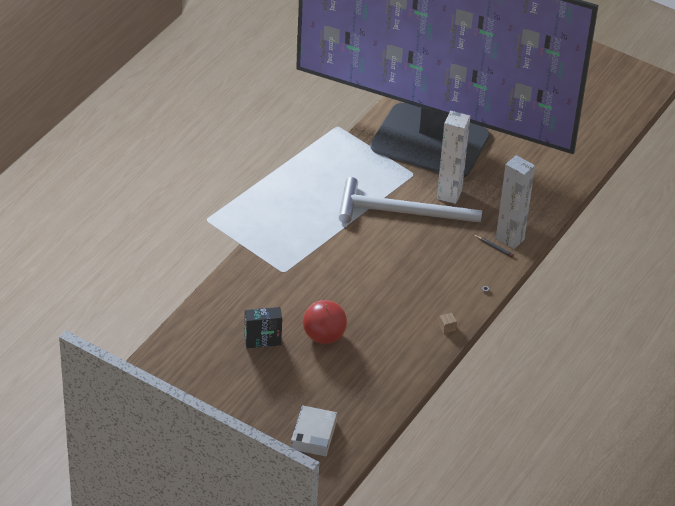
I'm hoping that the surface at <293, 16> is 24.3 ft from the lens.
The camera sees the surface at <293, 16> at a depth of 19.6 ft.
